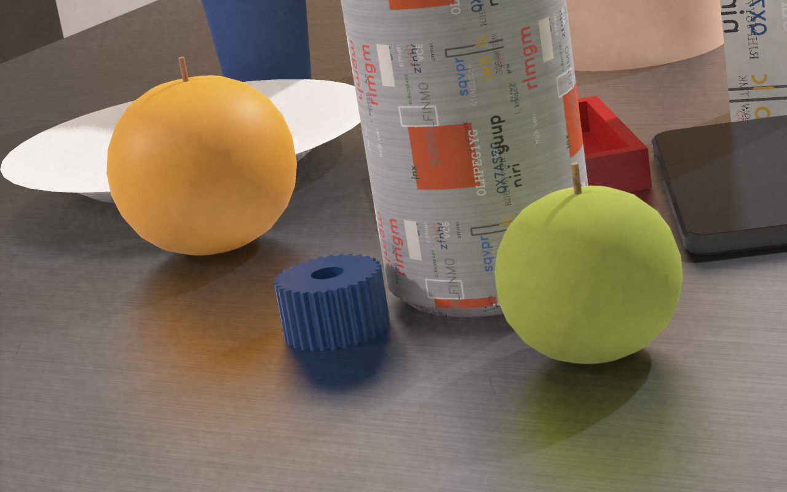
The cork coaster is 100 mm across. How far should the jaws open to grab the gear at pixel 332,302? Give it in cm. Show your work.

Distance from the camera ≈ 62.3 cm
Edge pixels: (279, 311), (385, 292)
Apparent size = sqrt((385 - 279)^2 + (311 - 292)^2) = 108 px
Focal length ≈ 1730 px
Physical size = distance from the camera * apparent size / focal length = 62.3 * 108 / 1730 = 3.9 cm
